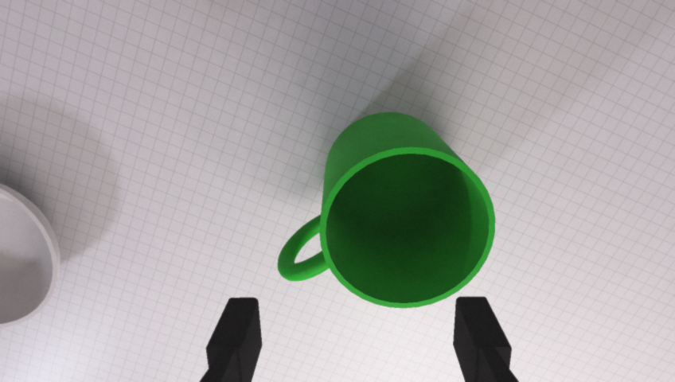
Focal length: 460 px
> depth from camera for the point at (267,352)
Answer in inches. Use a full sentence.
The point at (267,352) has a depth from the camera of 14.1 inches.
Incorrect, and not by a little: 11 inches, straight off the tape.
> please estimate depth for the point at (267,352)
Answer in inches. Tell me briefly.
The camera depth at the point at (267,352) is 11 inches.
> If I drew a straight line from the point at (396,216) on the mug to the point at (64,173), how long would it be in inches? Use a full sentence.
From the point at (396,216) on the mug to the point at (64,173) it is 6.9 inches.
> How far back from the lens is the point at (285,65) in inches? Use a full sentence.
The distance between the lens and the point at (285,65) is 8.8 inches.
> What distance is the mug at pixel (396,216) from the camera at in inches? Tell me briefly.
The depth of the mug at pixel (396,216) is 9.7 inches.
